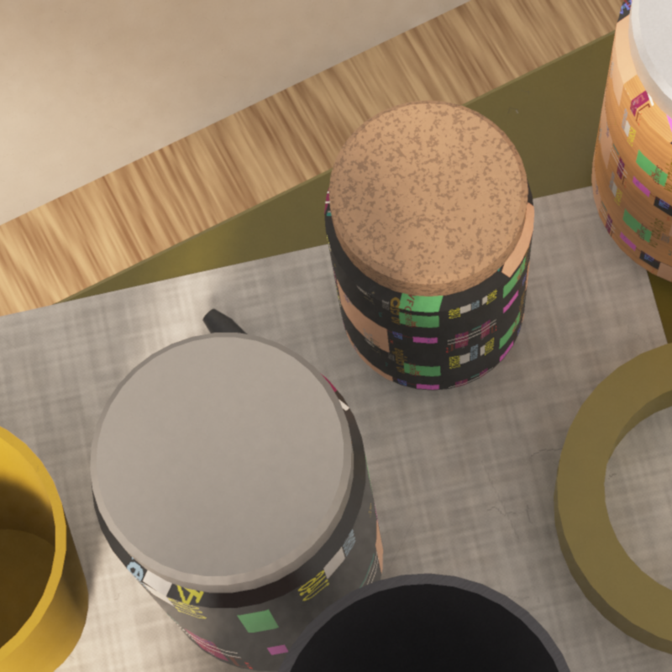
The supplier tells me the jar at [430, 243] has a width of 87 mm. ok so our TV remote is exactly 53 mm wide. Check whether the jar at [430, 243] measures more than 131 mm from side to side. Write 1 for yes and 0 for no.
0

